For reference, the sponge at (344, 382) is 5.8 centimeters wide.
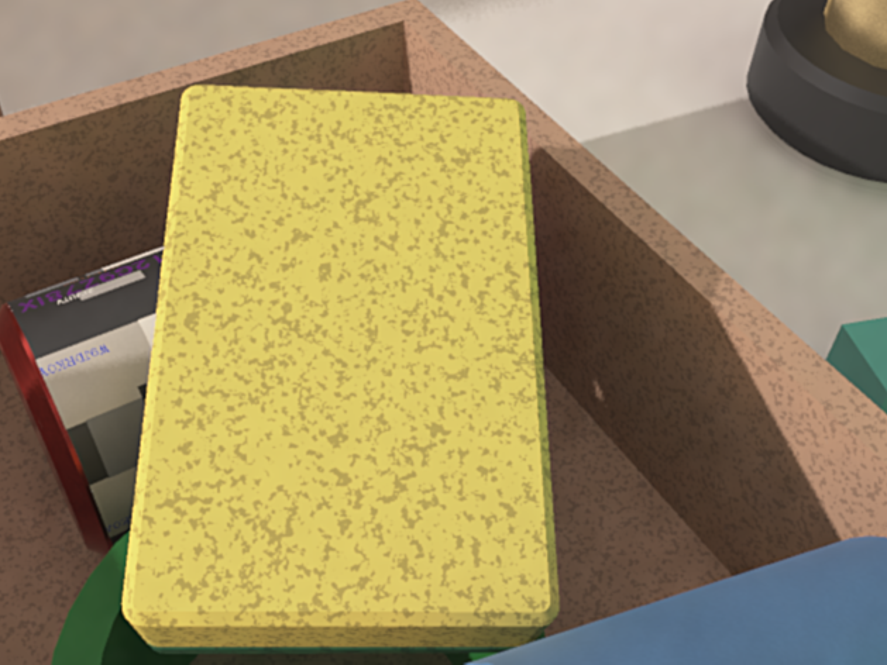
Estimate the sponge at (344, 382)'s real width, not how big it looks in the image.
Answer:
5.8 centimeters
